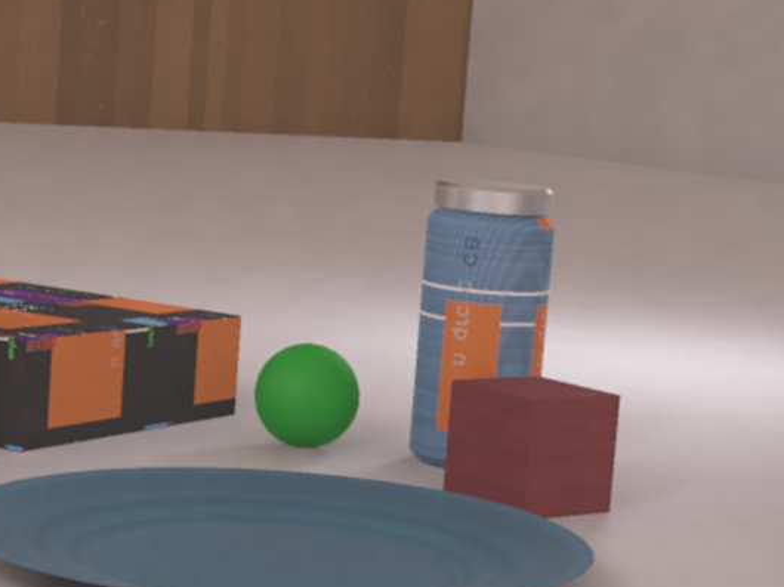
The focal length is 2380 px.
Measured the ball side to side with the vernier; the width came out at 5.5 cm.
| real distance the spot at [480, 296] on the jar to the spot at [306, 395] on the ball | 10.7 cm. |
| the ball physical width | 5.5 cm. |
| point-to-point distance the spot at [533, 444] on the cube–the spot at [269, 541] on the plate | 16.3 cm. |
